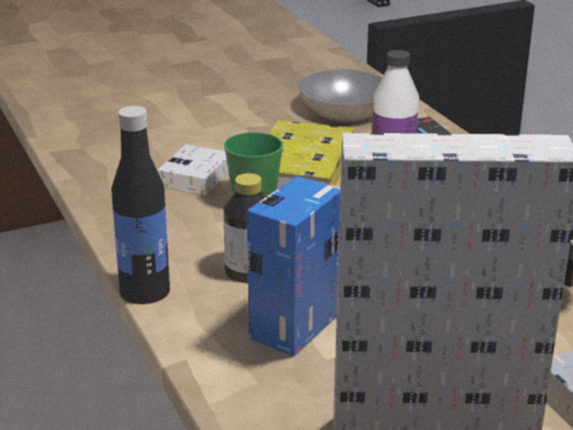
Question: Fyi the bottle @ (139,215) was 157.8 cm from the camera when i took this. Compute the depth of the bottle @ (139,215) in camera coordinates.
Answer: 157.8 cm

